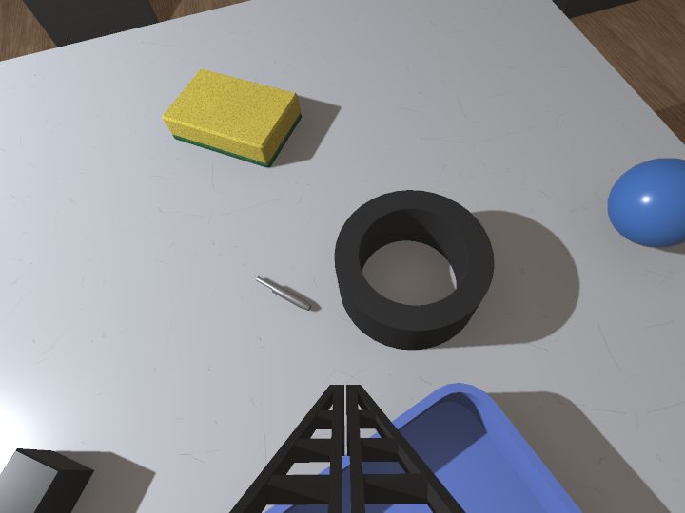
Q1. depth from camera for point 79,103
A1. around 45.7 cm

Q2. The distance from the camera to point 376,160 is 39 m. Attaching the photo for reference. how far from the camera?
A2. Roughly 39.3 cm. The 39 m figure must have the wrong number or unit.

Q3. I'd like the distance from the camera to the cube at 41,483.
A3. around 25.1 cm

